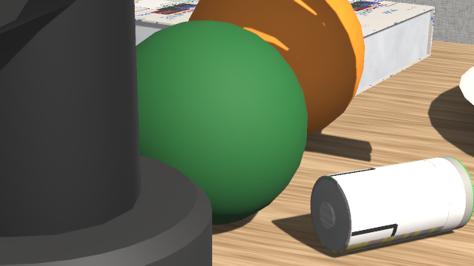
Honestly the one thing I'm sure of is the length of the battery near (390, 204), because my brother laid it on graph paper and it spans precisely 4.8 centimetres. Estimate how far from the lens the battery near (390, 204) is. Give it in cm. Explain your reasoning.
Physical span ≈ 4.8 cm (your figure)
Endpoints: (311, 217), (473, 191)
Span in pixels = √((473 − 311)² + (217 − 191)²) = 164 px
Focal length ≈ 890 px
Depth = focal length × physical span / span in pixels = 890 × 4.8 / 164 = 26.0 cm
